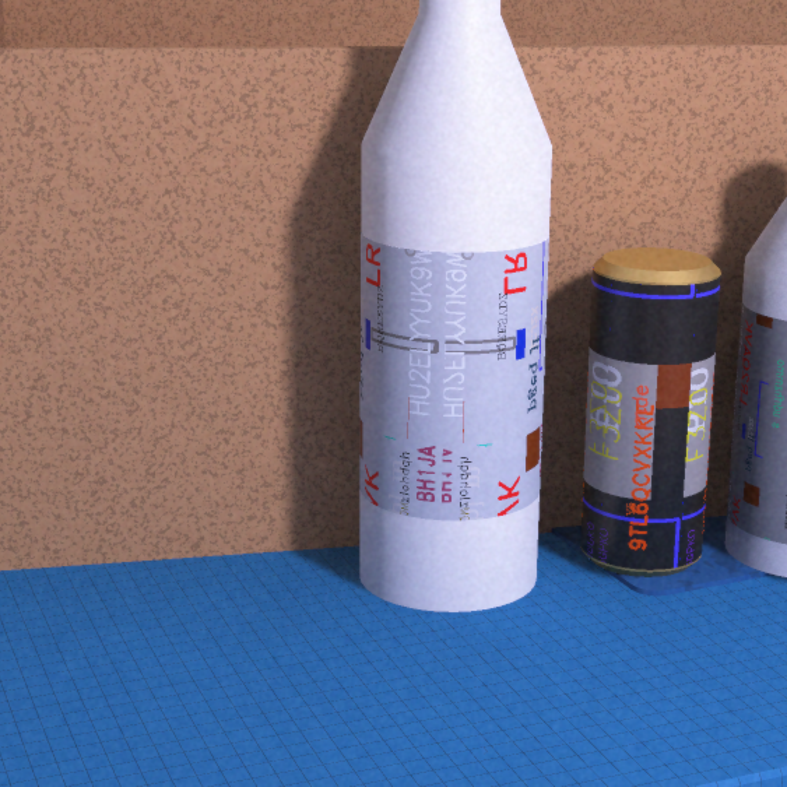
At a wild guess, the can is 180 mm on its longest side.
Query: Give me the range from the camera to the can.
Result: 691 mm
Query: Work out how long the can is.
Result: 139 mm
